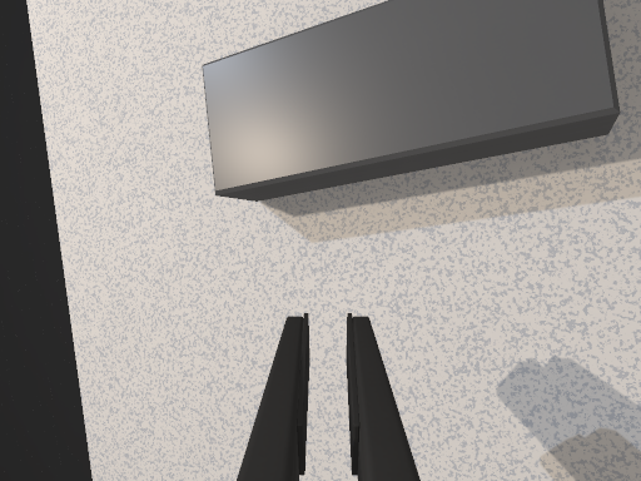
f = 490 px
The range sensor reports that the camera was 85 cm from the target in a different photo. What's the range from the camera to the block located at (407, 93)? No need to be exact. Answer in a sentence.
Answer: Measured from the camera, the block located at (407, 93) is 14 cm away.
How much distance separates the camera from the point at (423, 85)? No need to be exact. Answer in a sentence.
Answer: The distance from the camera to the point at (423, 85) is 13 cm.
